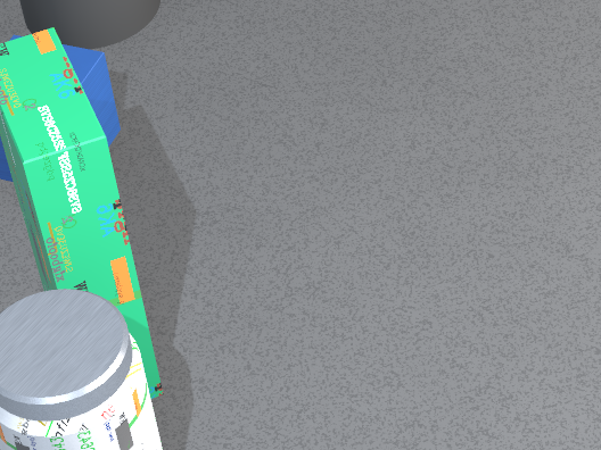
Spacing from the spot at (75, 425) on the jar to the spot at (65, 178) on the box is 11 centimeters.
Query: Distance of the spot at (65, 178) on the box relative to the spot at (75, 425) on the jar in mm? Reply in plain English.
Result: Straight-line distance, the spot at (75, 425) on the jar to the spot at (65, 178) on the box: 110 millimeters.
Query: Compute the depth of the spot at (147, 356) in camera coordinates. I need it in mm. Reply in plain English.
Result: The z-distance from the camera to the spot at (147, 356) is 837 millimeters.
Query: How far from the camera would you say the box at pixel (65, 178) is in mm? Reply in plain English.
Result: The camera sees the box at pixel (65, 178) at a depth of 742 millimeters.
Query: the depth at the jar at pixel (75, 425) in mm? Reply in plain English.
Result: The distance from the camera to the jar at pixel (75, 425) is 715 millimeters.
